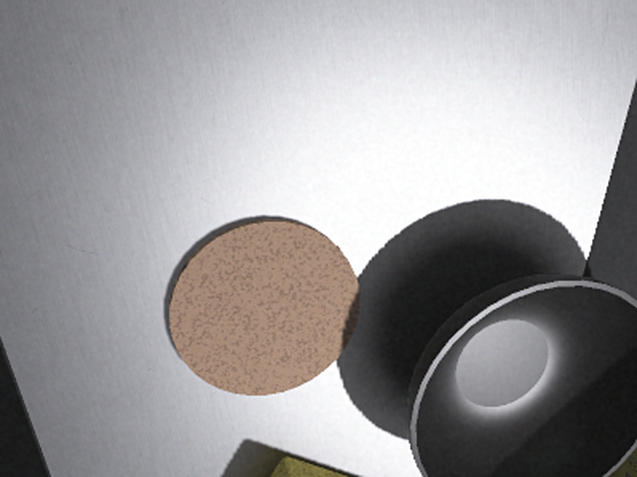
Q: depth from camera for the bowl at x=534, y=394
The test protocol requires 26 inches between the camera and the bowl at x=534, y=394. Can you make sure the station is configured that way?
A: about 18.7 inches
